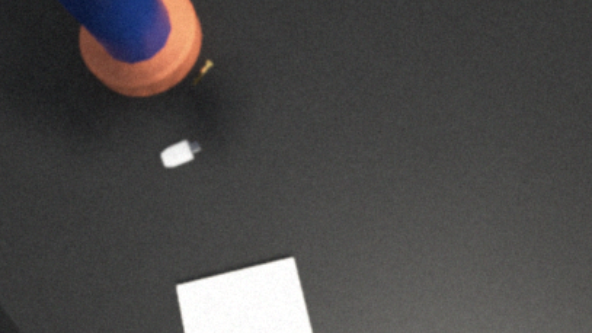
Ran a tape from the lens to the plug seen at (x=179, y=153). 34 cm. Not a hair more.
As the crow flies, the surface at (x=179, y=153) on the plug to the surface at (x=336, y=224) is 11.4 cm.
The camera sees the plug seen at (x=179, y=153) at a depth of 34 cm.
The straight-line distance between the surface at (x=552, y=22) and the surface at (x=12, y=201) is 38.4 cm.
